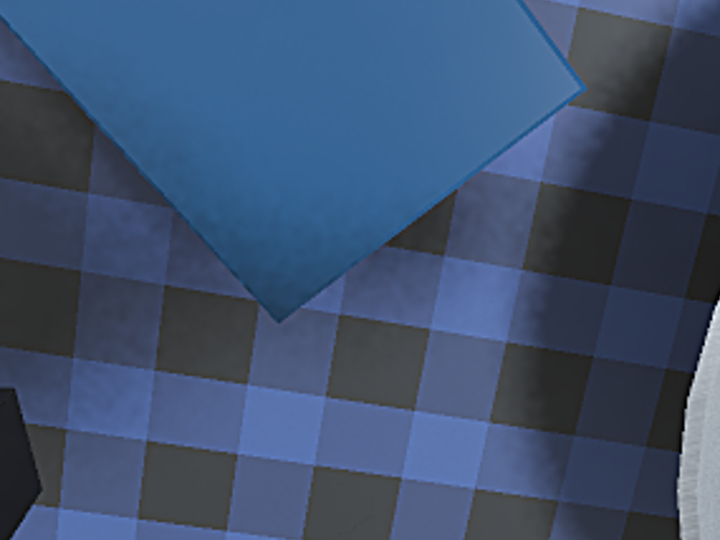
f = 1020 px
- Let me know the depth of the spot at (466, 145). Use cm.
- 14.7cm
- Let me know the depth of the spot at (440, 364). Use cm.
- 20cm
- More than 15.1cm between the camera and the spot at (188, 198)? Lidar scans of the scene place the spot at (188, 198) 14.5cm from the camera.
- no
